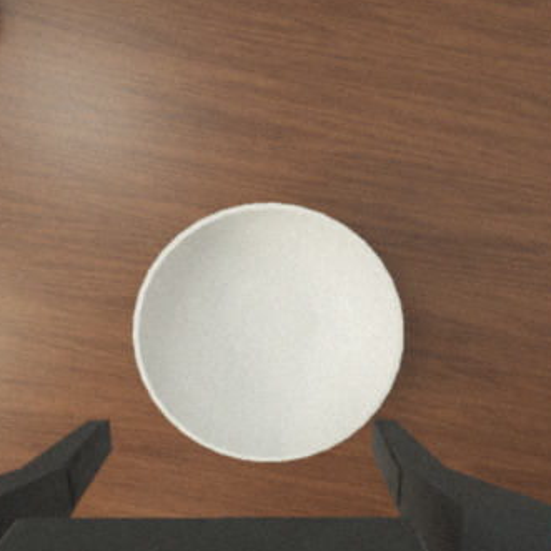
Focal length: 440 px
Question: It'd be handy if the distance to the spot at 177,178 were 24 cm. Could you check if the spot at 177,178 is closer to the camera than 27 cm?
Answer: No.

